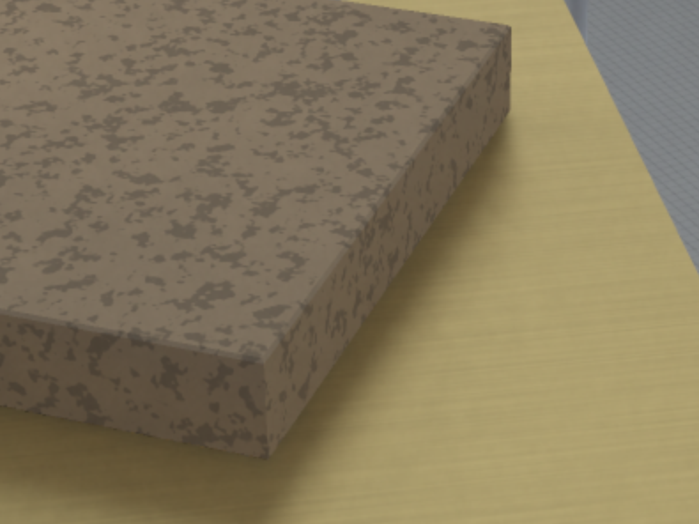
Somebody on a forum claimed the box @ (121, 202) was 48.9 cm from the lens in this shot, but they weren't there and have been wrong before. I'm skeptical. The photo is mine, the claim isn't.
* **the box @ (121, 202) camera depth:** 58.2 cm
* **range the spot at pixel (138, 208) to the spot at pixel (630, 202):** 12.1 cm
